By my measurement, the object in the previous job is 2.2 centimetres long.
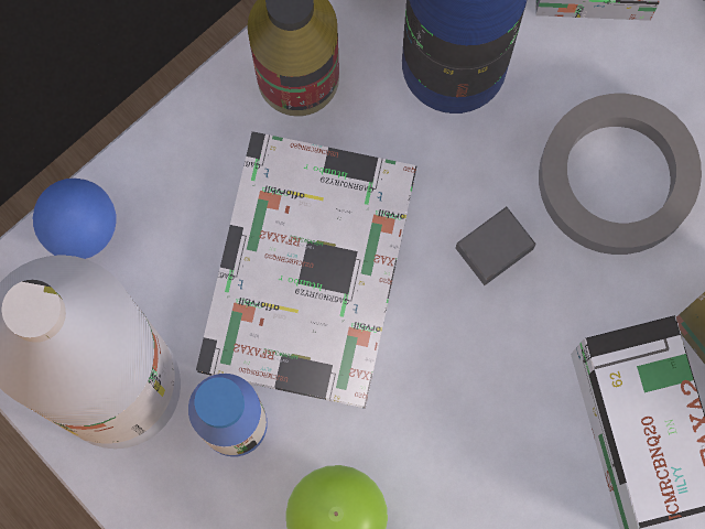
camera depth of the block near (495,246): 115.6 centimetres.
